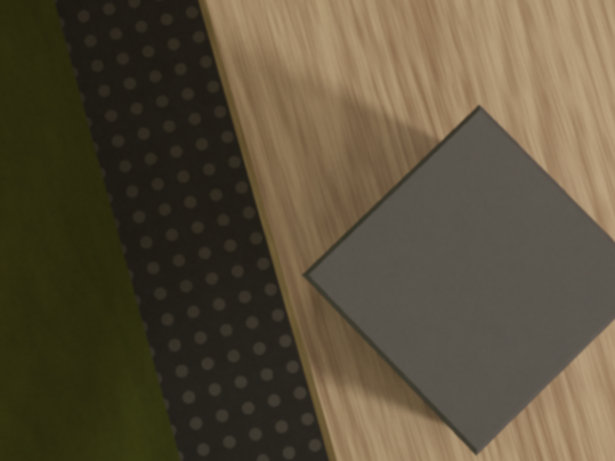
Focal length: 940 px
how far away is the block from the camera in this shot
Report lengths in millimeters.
191 millimeters
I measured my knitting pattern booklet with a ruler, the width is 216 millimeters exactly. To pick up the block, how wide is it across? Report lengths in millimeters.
50 millimeters
